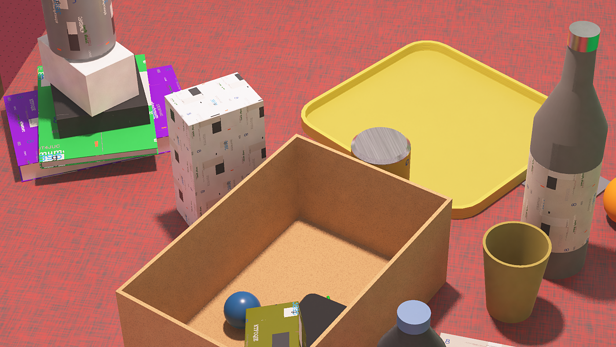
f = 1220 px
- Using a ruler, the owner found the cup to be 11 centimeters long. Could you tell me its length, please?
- No need to estimate: it's 11 centimeters.
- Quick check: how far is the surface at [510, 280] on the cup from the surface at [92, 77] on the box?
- 57 centimeters
